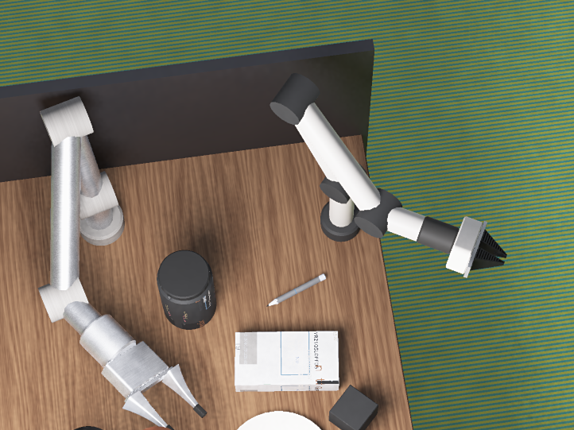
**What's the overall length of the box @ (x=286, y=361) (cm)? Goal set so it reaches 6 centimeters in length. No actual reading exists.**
17 centimeters.

